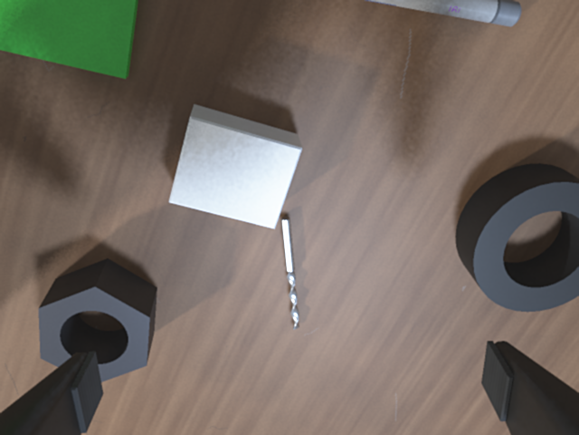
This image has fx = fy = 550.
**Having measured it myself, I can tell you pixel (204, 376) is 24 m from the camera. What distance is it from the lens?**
Roughly 23.8 cm. The 24 m figure must have the wrong number or unit.

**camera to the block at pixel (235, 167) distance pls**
Approximately 18 cm.

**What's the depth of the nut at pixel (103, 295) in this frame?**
Approximately 19.3 cm.

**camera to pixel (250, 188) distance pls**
Approximately 18.4 cm.

